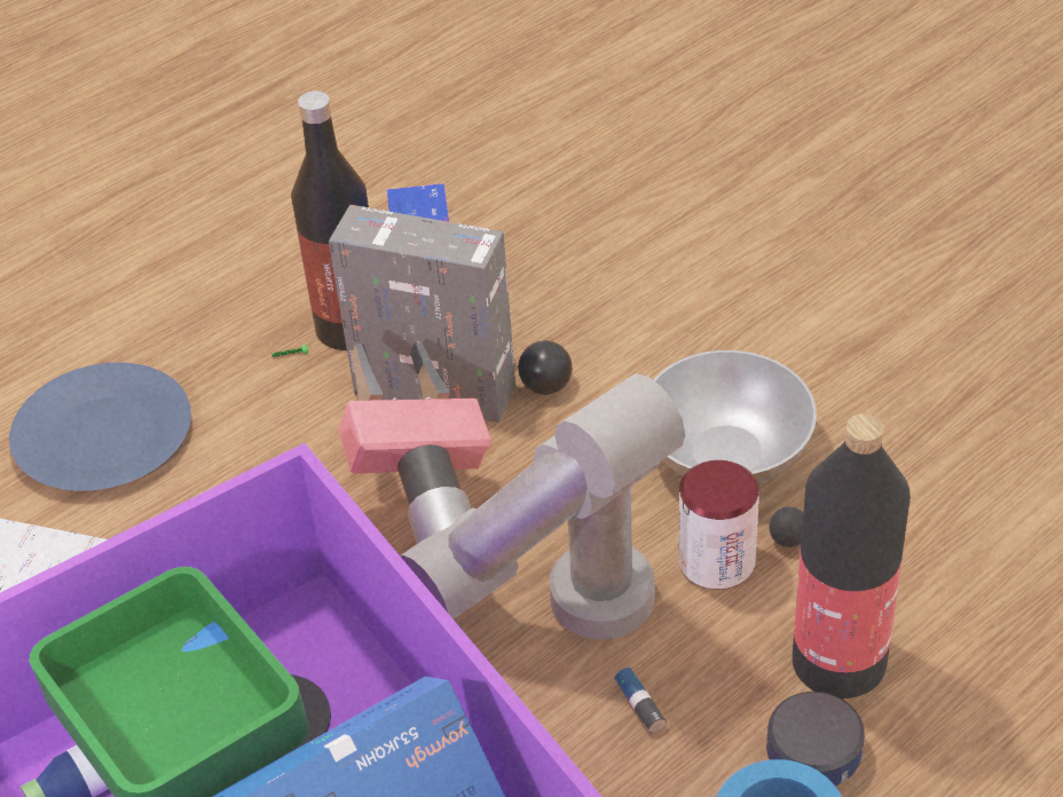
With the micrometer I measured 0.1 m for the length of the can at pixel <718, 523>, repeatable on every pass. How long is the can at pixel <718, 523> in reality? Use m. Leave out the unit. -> 0.1
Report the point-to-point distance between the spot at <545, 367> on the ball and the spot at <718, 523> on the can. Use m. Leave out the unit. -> 0.25
